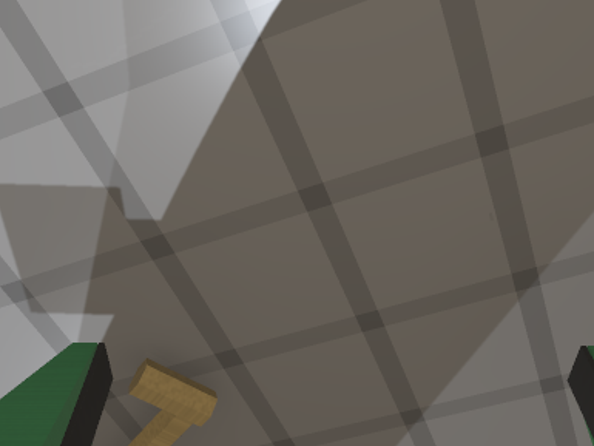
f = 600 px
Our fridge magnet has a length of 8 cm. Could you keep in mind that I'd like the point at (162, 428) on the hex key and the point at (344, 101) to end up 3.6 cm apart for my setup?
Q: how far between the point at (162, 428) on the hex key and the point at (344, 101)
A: About 10.3 cm apart.
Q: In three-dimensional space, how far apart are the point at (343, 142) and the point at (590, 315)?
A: Estimated: 7.9 cm.
